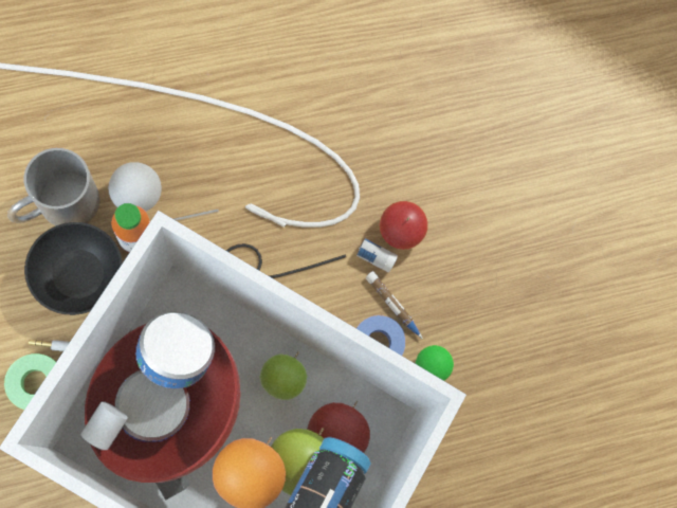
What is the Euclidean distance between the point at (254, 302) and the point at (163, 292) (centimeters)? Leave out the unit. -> 14.7
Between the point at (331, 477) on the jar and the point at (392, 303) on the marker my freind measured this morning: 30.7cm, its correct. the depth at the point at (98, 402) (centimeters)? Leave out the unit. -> 122
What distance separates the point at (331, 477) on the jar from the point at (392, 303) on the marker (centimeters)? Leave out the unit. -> 30.7
